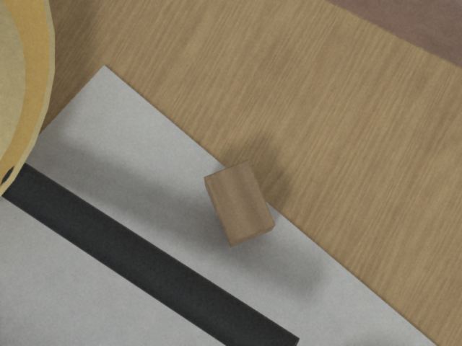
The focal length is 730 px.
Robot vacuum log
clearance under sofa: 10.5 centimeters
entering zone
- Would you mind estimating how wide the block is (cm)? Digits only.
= 2.6
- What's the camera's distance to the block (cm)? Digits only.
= 38.5
